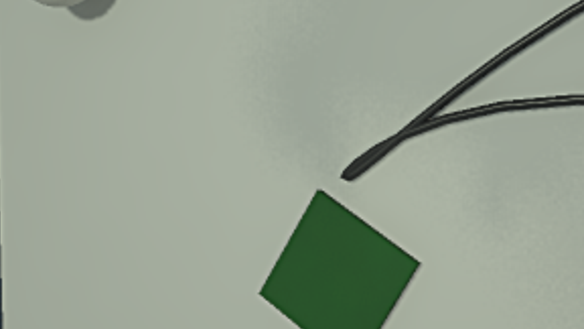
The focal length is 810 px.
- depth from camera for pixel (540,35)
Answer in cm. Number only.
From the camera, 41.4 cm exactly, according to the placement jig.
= 41.4
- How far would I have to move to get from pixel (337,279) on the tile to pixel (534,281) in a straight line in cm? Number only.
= 11.5
